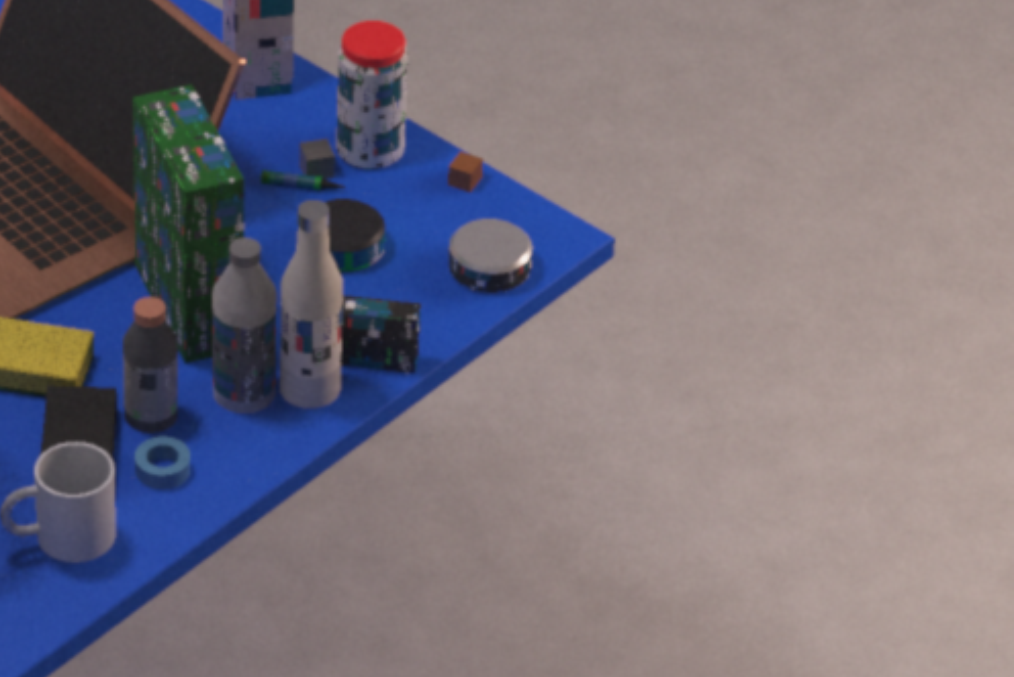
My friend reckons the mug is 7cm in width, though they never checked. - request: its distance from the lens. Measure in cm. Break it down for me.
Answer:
Real size ~ 8.9 cm
Edges: (36, 479), (114, 524)
Apparent size = sqrt((114 - 36)**2 + (524 - 479)**2) = 90 px
Focal length ~ 4130 px
Distance from the camera = focal length * real size / apparent size = 4130 * 8.9 / 90 = 408.4 cm
